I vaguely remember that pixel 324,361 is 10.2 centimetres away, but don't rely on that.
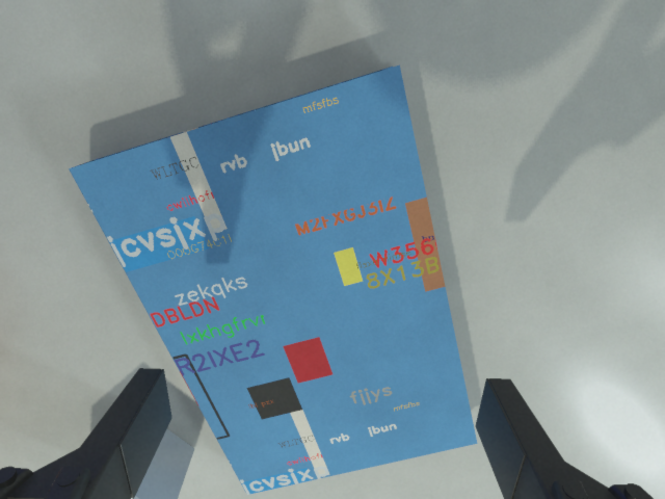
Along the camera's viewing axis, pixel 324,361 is 19.3 centimetres out.
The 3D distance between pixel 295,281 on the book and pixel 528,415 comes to 9.9 centimetres.
